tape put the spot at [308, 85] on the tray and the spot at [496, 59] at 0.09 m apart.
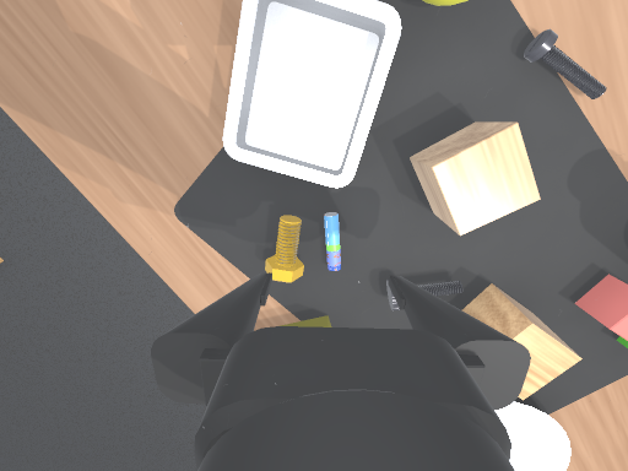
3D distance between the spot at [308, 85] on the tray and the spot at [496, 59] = 0.09 m
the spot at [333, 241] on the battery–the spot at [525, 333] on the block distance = 0.11 m
